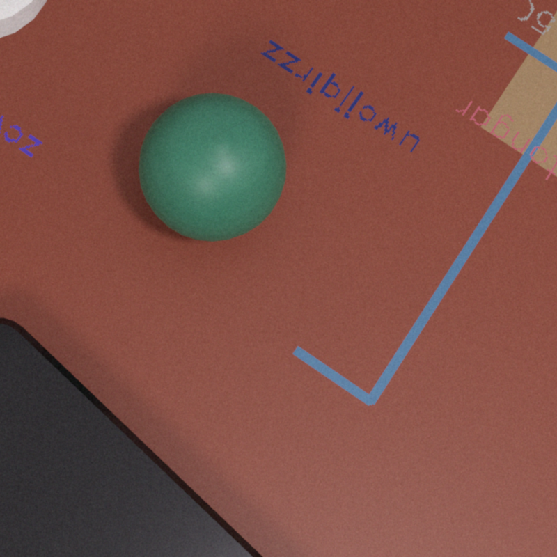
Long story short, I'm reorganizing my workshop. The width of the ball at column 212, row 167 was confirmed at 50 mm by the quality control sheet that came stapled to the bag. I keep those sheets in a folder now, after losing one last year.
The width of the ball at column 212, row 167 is 50 mm.
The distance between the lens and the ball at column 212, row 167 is 370 mm.
